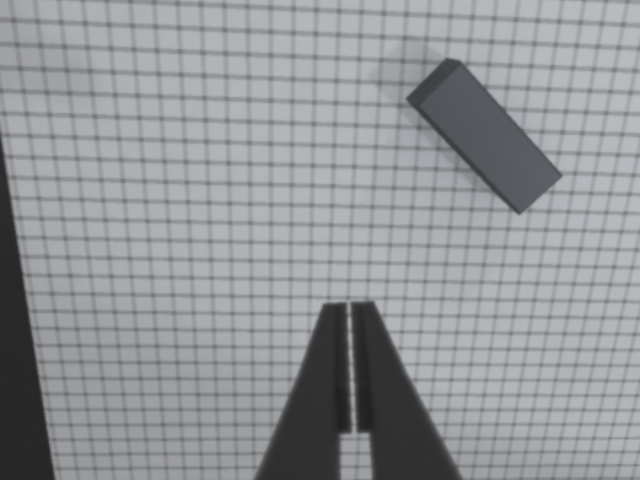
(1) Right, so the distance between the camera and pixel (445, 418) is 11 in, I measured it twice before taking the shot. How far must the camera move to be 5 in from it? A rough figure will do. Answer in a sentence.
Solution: It works out to 6 in.
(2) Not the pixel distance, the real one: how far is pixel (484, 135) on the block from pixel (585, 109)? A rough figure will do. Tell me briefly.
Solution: Straight line: 2 in.
